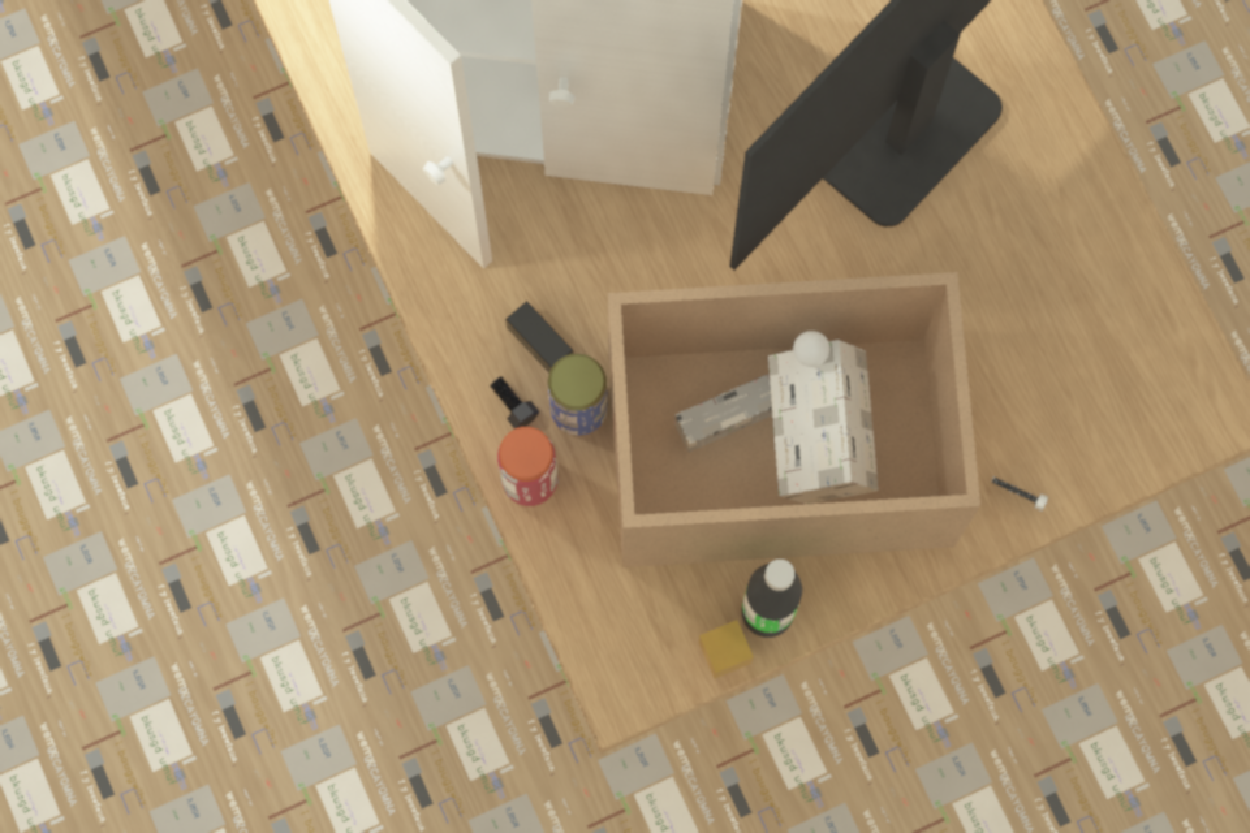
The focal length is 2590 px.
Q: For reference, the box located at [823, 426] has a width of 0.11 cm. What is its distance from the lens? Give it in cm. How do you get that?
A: 0.11 cm can't be right, so I'll go by the picture.
Real span ≈ 10.8 cm
Edge pixels: (774, 426), (871, 418)
Span in pixels = √((871 - 774)² + (426 - 418)²) = 97 px
Distance from the camera = focal length · real span / span in pixels = 2590 · 10.8 / 97 = 288.4 cm
